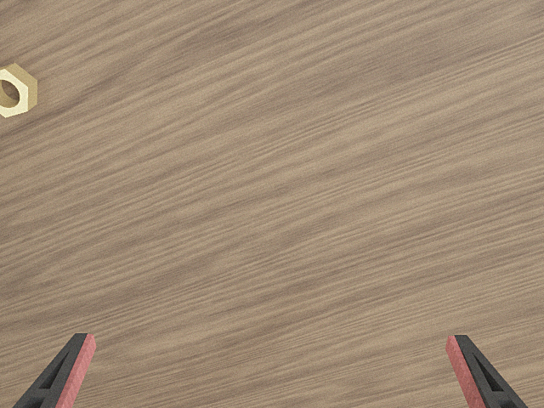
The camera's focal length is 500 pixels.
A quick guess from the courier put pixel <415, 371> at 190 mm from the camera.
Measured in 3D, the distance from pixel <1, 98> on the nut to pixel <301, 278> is 143 mm.
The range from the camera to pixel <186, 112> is 189 mm.
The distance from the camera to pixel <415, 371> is 259 mm.
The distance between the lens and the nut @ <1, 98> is 182 mm.
